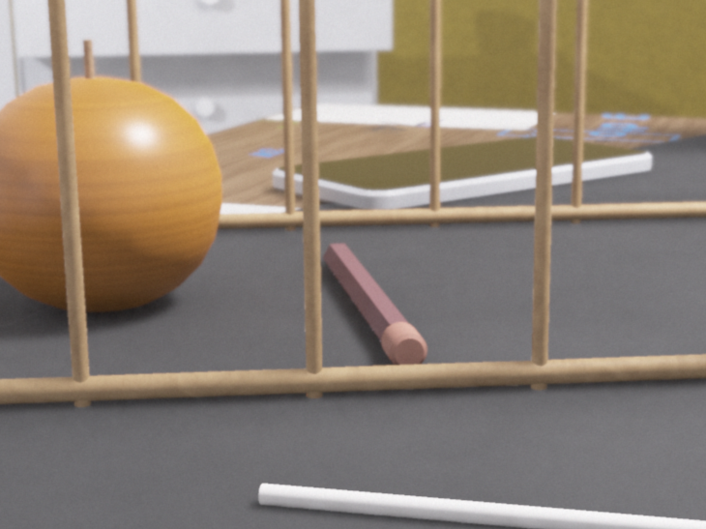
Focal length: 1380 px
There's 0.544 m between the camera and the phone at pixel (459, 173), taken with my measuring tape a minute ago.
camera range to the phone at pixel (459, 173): 0.544 m
